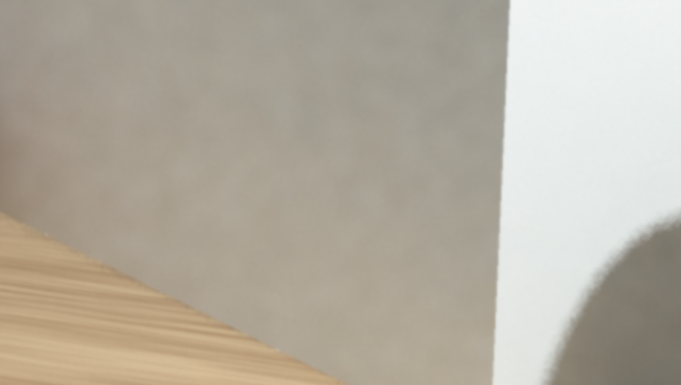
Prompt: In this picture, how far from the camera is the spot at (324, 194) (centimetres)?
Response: It's roughly 60.3 centimeters from the lens.

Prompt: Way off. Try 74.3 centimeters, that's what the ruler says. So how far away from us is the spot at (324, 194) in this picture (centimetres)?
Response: 74.3 centimeters from the camera.

